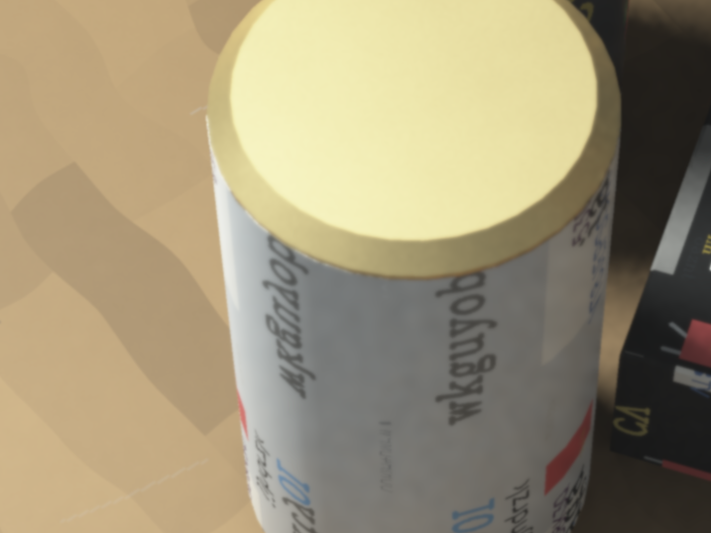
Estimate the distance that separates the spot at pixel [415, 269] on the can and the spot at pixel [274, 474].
8.7 centimetres
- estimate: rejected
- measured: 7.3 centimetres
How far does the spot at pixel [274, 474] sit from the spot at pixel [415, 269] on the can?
7.3 centimetres
